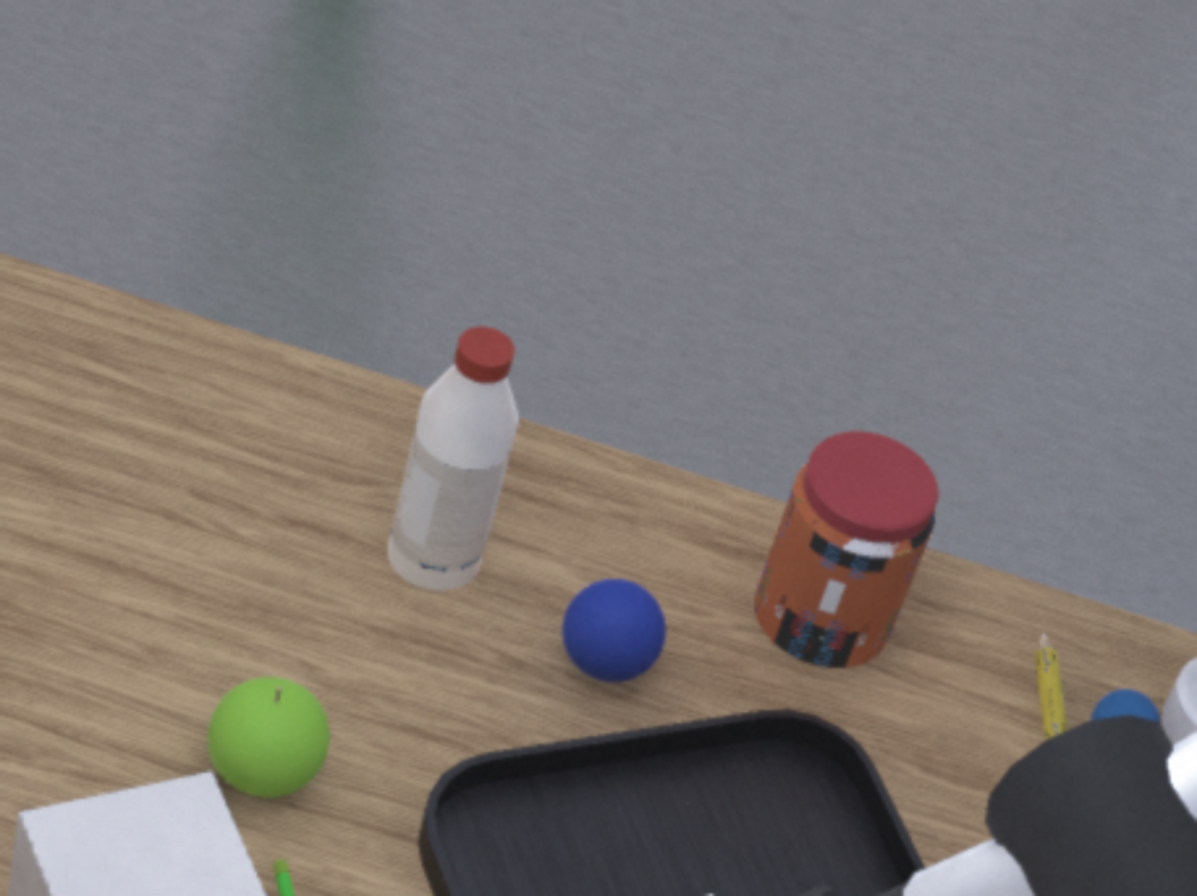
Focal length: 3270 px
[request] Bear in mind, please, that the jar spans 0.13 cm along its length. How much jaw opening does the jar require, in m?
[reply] 0.08 meters
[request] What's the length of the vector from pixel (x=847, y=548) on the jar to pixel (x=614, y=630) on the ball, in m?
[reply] 0.13 meters
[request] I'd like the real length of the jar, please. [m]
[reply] About 0.13 meters, going by the photo. Is 0.13 cm a typo?
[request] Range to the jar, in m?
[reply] 1.77 meters
